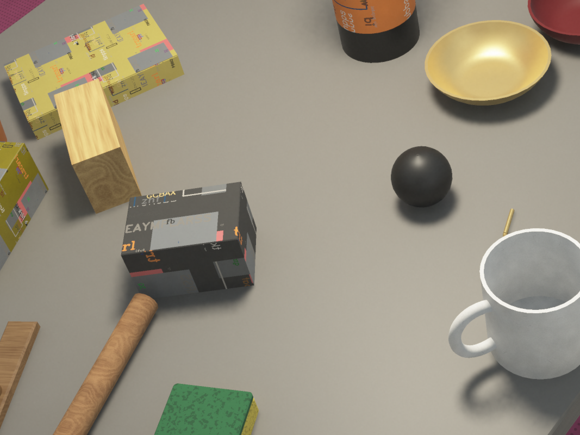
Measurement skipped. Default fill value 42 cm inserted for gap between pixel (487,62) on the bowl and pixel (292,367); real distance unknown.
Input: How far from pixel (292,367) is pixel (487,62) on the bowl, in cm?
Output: 41.3
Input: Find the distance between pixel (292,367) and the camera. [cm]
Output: 89.6
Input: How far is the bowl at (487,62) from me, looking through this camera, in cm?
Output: 110.6
